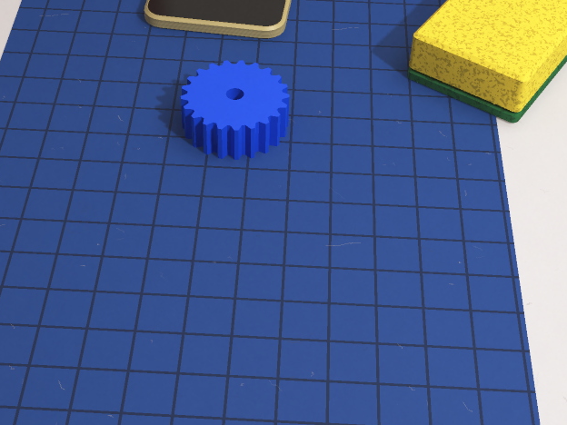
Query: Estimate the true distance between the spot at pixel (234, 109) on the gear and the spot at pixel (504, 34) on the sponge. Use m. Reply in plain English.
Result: Somewhere around 0.142 meters.
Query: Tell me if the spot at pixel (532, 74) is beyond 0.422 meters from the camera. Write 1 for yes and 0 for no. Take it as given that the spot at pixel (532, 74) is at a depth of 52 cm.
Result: 1
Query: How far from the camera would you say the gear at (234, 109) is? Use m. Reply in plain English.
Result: Depth: 0.509 meters.
